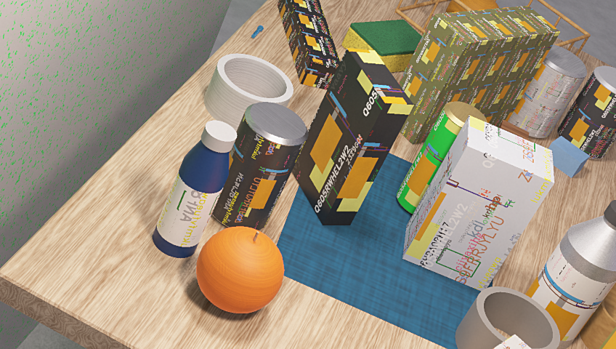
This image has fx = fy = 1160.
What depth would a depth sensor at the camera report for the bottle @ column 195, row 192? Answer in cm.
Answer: The bottle @ column 195, row 192 sits about 105.5cm away.
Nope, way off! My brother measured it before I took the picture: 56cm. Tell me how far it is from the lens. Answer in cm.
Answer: No need to estimate: it's 56cm.
